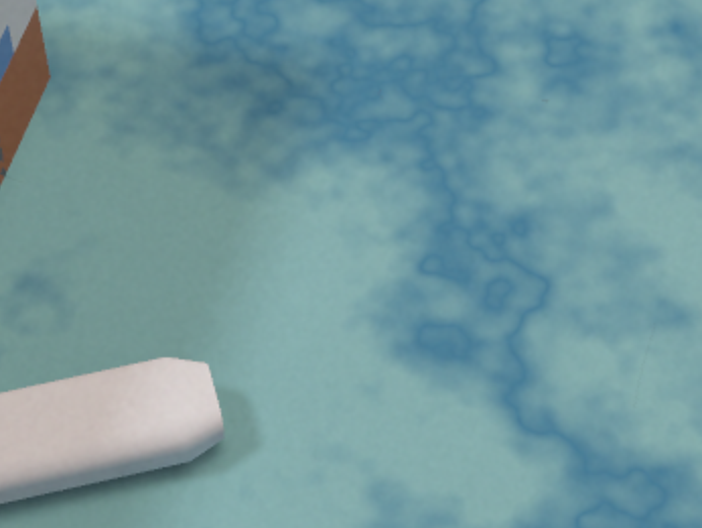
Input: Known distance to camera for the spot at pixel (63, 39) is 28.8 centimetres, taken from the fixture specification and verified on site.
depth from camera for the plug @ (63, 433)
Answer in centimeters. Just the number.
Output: 24.1
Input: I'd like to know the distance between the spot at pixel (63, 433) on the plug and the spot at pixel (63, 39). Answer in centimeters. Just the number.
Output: 6.8
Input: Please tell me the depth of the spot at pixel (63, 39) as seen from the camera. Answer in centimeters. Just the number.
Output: 28.8
